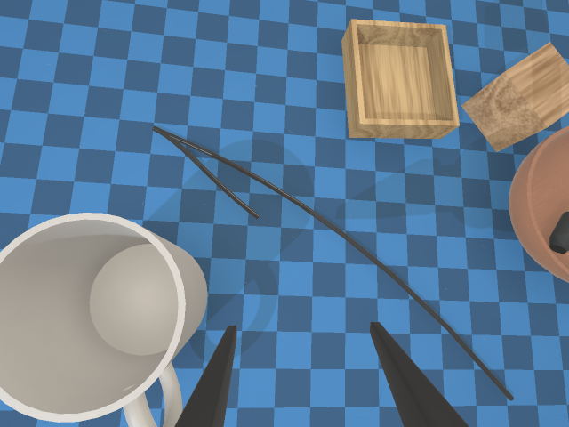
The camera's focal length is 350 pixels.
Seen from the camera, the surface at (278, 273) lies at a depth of 27 centimetres.
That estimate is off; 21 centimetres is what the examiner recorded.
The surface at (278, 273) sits 21 centimetres from the camera.
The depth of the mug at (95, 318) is 19 centimetres.
